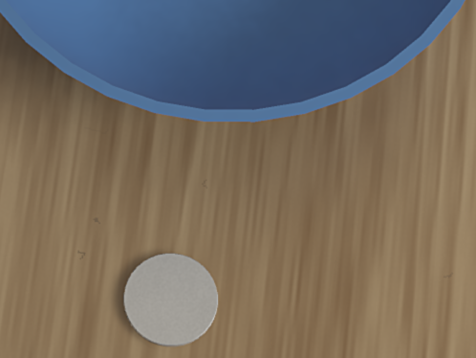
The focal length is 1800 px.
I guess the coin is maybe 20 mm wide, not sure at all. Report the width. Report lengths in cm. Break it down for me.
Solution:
Distance ~ 45.3 cm
Edge pixels: (123, 300), (217, 300)
Size in the image = 217 - 123 = 94 px
Actual size = distance * size in the image / focal length = 45.3 * 94 / 1800 = 2.4 cm
